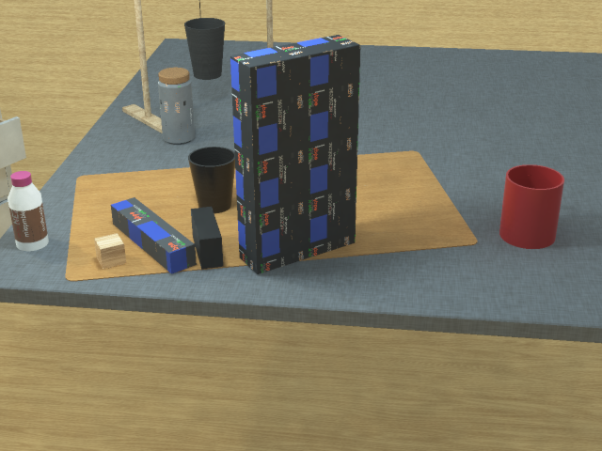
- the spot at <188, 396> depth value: 2.23 m
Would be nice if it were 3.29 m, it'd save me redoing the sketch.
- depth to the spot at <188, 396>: 2.23 m
